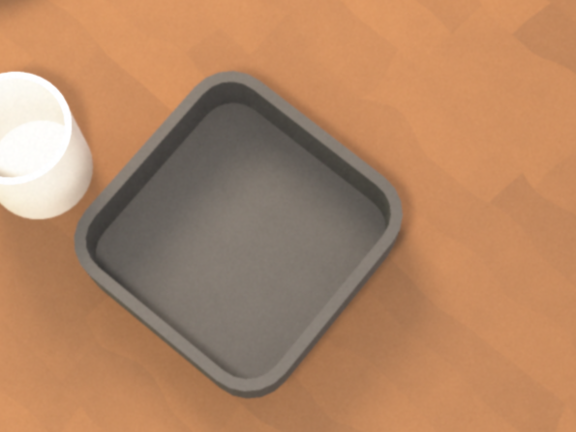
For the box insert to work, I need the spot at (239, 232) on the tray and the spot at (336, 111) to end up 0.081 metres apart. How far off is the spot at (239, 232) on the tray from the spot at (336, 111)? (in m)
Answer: Approx. 0.104 metres
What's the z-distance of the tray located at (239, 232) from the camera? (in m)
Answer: Approx. 0.79 metres
